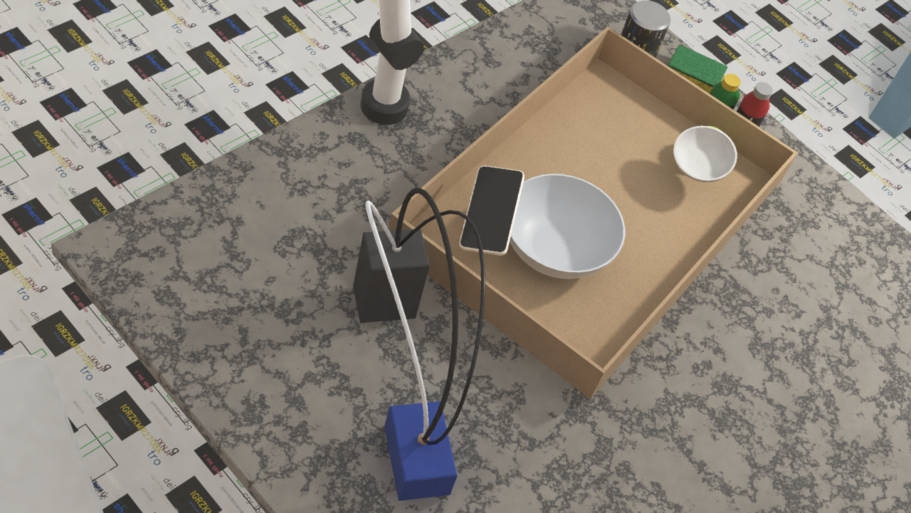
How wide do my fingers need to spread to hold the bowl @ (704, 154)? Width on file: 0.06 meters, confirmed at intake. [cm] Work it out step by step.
True size = 6.0 cm (as stated)
There's nothing to calculate: the width is 6.0 cm.
